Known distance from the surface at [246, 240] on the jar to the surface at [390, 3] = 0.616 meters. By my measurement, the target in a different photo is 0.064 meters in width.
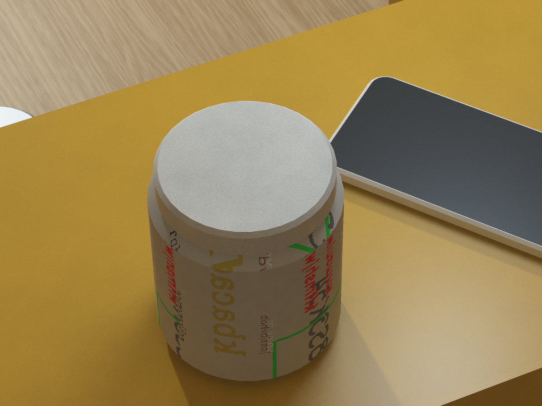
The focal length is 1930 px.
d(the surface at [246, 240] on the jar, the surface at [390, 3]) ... 0.616 meters
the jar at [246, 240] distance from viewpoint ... 0.767 meters
